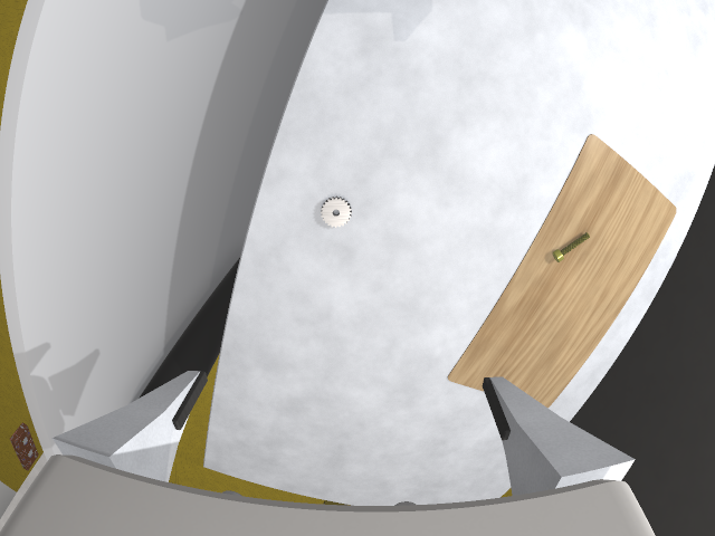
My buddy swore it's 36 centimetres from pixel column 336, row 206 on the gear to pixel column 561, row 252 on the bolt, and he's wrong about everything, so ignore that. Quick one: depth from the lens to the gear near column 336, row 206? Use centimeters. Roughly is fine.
around 39 centimetres
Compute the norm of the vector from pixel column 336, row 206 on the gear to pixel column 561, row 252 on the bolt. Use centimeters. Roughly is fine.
around 27 centimetres
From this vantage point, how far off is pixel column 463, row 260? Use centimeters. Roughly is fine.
around 42 centimetres
